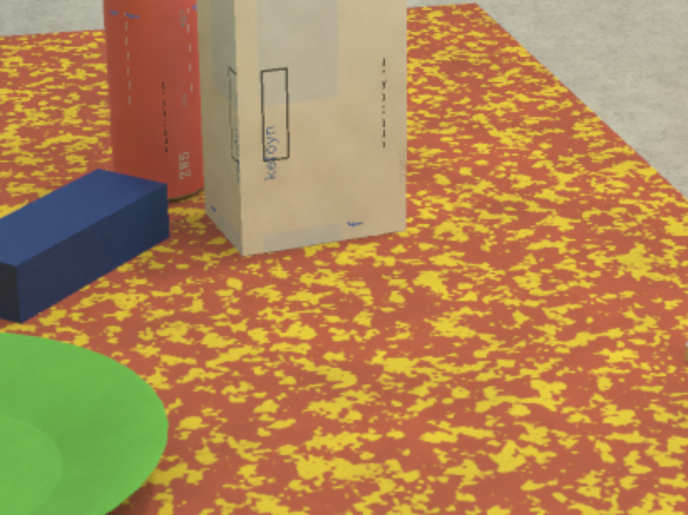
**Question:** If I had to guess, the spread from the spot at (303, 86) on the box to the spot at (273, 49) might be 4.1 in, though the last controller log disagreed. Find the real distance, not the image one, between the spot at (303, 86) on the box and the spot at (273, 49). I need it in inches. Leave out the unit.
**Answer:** 1.1

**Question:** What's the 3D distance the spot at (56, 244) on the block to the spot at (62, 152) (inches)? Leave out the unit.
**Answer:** 8.6

